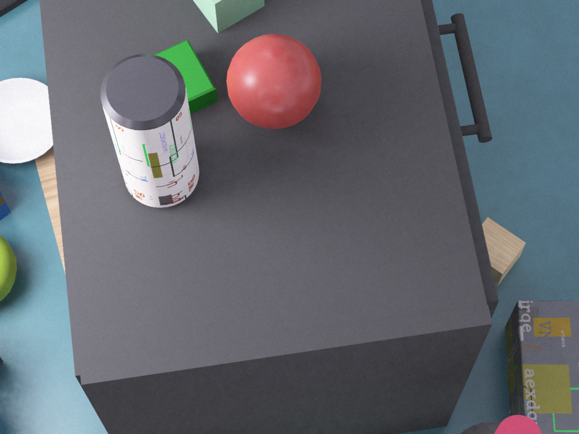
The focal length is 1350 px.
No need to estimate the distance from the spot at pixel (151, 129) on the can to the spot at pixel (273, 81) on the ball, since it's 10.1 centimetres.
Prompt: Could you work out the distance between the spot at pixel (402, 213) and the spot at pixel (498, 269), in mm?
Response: 246 mm

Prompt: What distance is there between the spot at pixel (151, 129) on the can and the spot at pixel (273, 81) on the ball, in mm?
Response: 101 mm

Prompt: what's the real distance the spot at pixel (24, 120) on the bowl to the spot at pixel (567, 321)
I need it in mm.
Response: 462 mm

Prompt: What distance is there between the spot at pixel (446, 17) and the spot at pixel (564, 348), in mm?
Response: 323 mm

